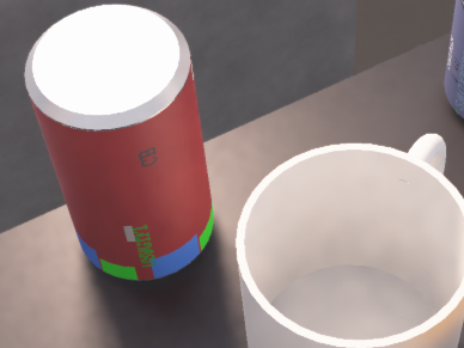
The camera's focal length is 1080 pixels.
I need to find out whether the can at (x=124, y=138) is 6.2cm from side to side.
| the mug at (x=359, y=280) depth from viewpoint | 50cm |
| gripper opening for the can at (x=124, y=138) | 6.3cm |
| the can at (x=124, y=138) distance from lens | 41.6cm |
